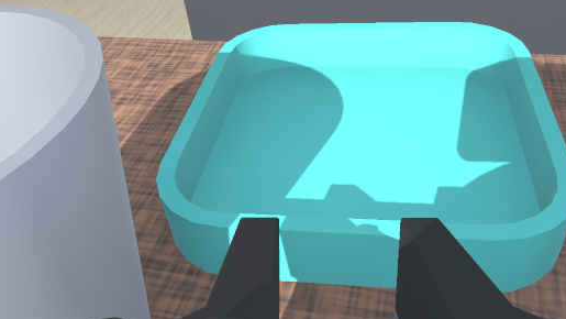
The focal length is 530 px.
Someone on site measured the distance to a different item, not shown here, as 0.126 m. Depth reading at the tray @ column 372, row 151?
~0.177 m

